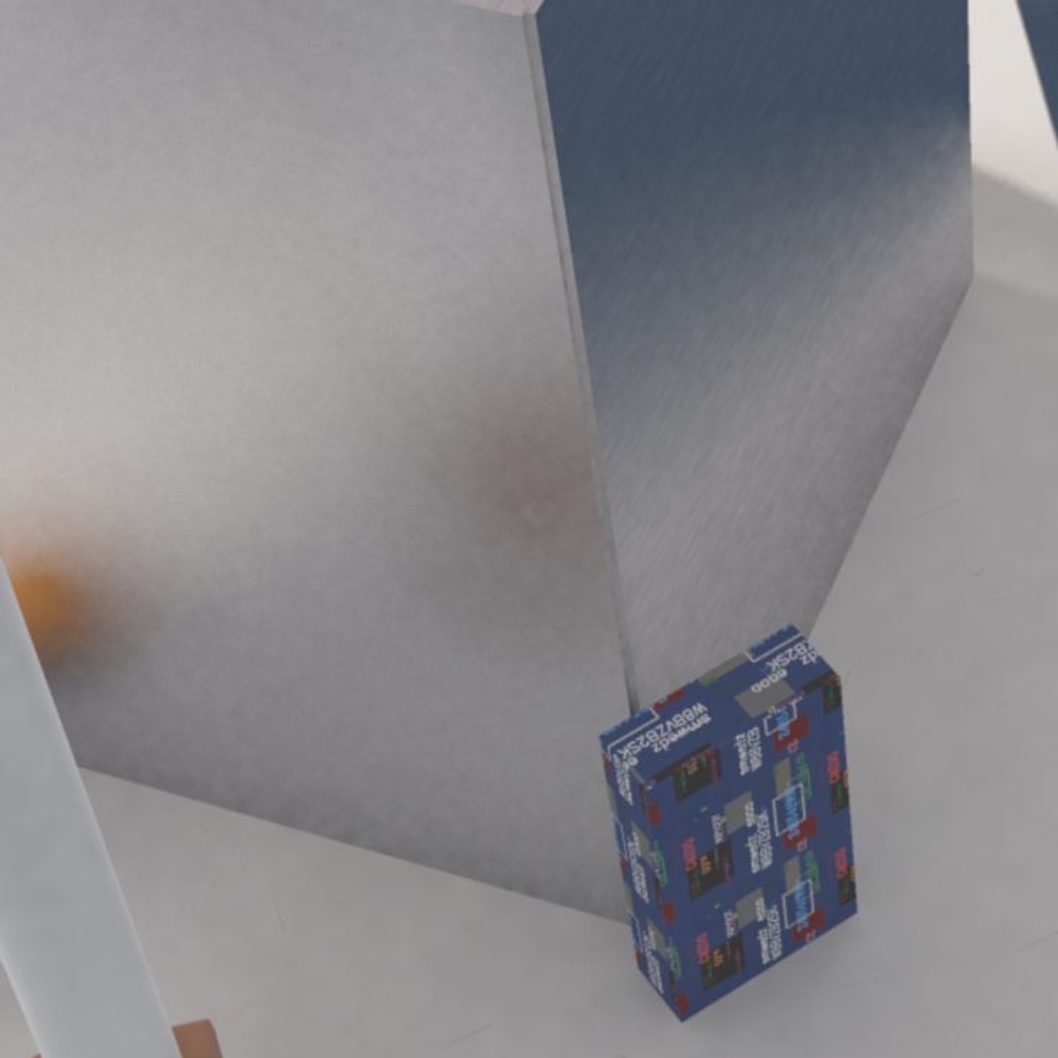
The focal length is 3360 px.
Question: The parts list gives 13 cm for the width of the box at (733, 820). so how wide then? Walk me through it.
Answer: Real size ≈ 13.0 cm (given)
Answer: 13.0 cm
